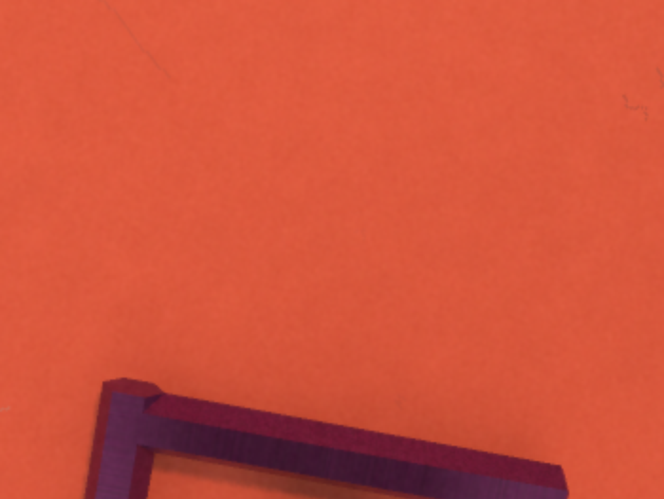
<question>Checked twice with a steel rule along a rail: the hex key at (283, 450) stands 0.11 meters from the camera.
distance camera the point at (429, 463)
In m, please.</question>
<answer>approx. 0.112 meters</answer>
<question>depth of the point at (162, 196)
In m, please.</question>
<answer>approx. 0.114 meters</answer>
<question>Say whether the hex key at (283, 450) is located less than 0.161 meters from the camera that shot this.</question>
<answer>yes</answer>
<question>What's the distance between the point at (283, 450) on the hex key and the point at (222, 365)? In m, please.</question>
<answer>approx. 0.017 meters</answer>
